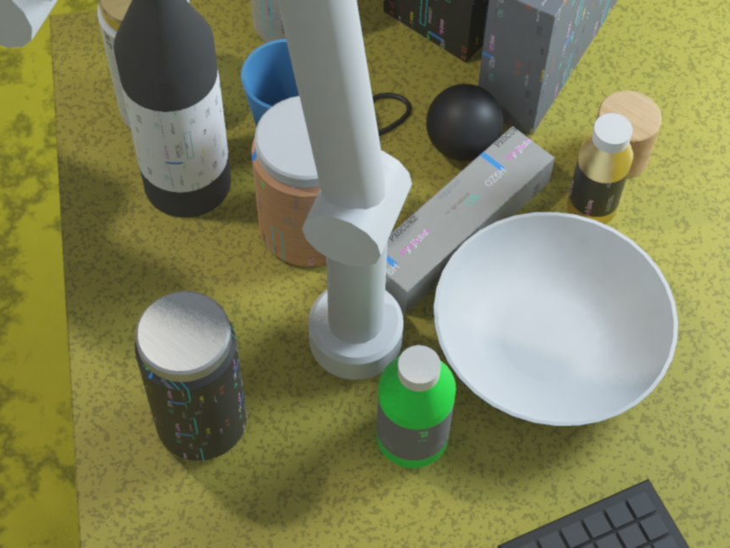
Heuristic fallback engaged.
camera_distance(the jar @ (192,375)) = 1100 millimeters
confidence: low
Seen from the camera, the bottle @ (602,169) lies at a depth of 1134 millimeters.
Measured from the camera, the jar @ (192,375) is 964 millimeters away.
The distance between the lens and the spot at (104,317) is 1153 millimeters.
